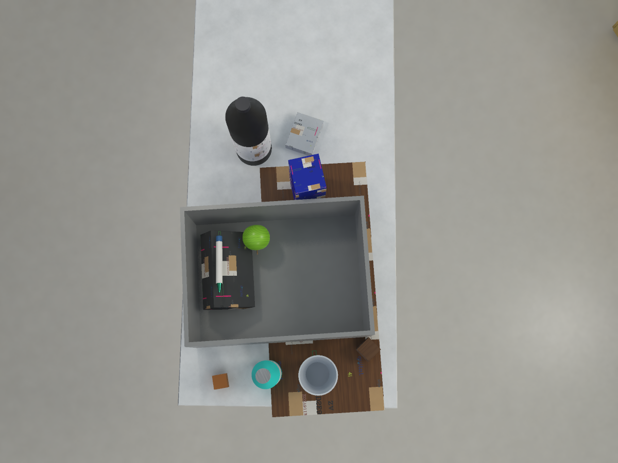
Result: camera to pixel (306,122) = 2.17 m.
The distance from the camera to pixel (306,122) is 2.17 m.
